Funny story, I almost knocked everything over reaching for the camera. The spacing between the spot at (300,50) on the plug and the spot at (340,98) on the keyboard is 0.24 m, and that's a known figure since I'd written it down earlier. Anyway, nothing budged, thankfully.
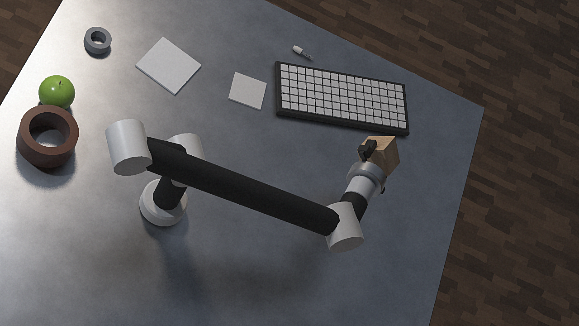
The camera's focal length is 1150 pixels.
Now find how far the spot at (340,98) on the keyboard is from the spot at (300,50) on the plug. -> 0.24 m
